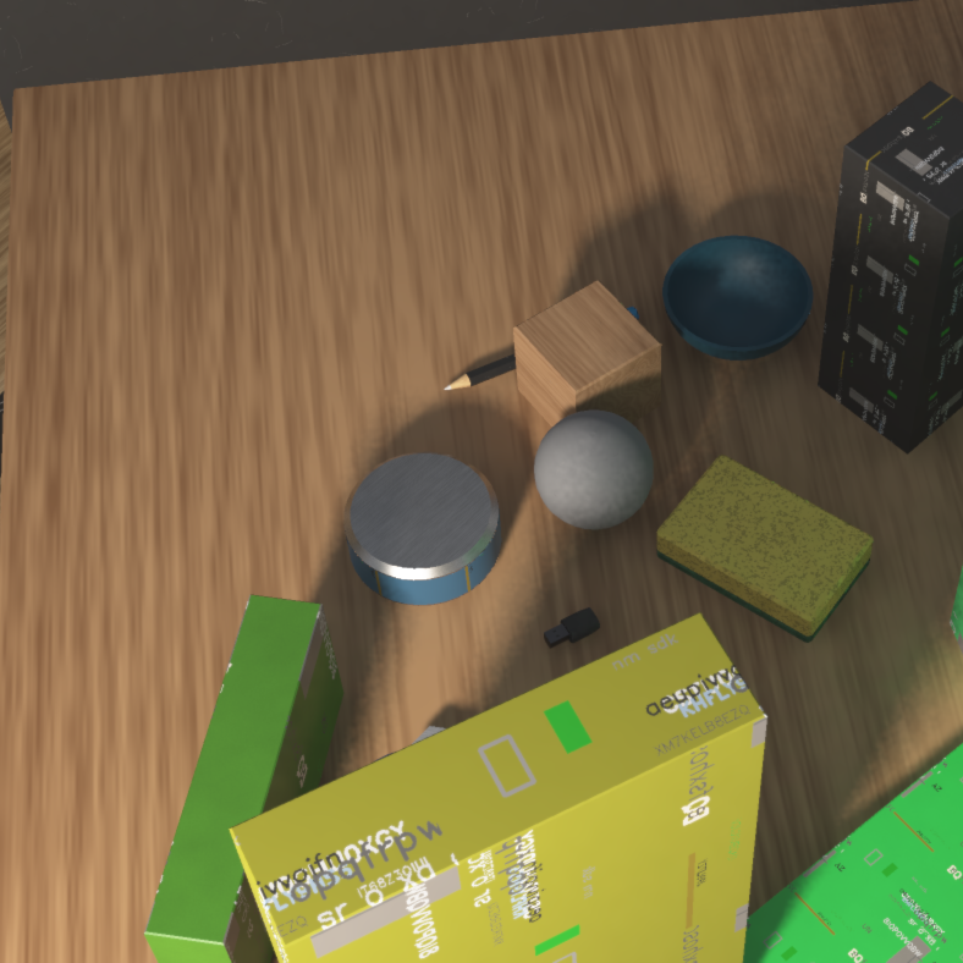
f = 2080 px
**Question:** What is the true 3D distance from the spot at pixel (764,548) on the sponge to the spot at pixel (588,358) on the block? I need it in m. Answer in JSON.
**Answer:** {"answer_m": 0.147}

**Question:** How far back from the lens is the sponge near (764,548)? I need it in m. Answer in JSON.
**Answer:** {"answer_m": 1.143}

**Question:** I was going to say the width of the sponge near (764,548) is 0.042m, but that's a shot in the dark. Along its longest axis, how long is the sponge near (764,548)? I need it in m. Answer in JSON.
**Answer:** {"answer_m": 0.106}

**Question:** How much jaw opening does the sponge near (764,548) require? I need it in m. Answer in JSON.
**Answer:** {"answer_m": 0.07}

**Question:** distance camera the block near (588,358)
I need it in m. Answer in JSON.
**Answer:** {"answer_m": 1.172}

